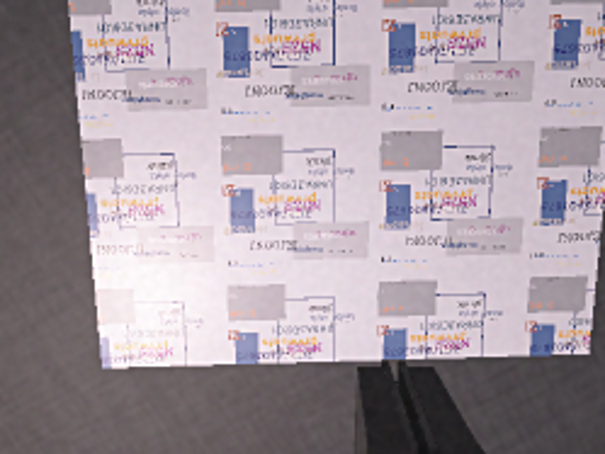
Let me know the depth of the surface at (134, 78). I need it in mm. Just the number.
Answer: 274
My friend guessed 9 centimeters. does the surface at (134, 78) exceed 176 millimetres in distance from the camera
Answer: yes
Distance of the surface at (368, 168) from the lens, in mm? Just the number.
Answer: 290
